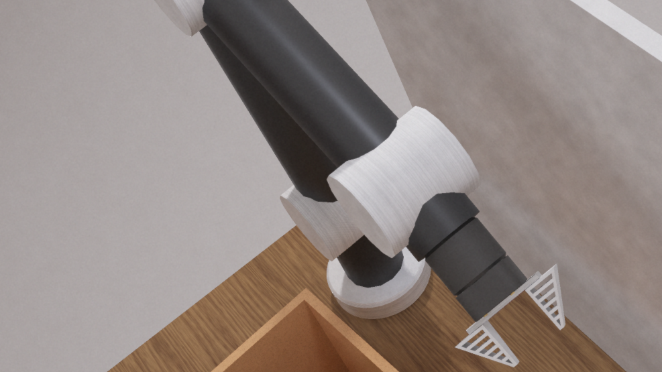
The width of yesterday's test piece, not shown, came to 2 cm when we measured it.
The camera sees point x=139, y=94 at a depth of 362 cm.
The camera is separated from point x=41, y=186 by 352 cm.
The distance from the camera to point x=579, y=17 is 121 cm.
